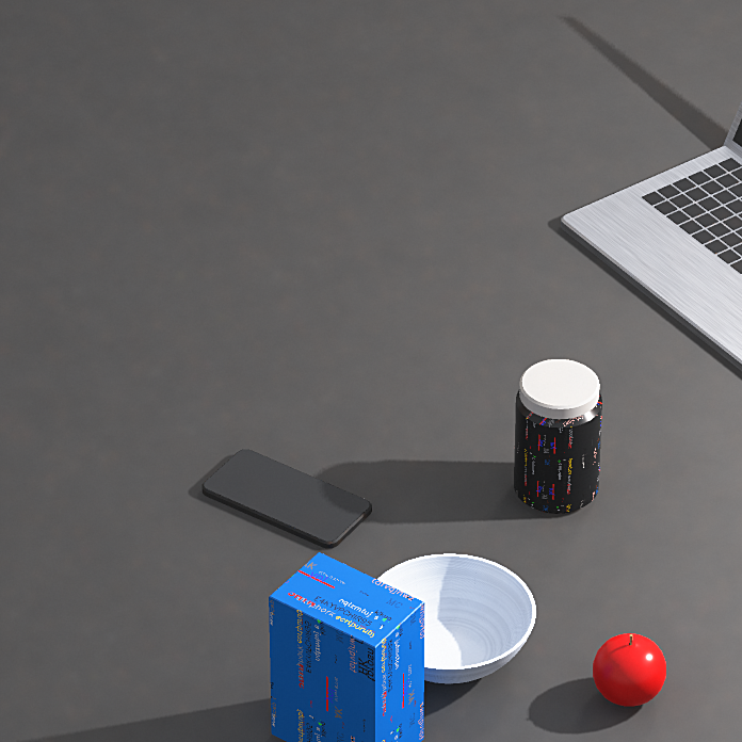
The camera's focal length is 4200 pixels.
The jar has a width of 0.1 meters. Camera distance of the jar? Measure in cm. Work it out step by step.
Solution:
True span ≈ 10.0 cm (from the question)
Endpoints: (514, 435), (601, 437)
Apparent span = sqrt((601 - 514)^2 + (437 - 435)^2) = 87 px
Depth = focal length * true span / apparent span = 4200 * 10.0 / 87 = 482.8 cm
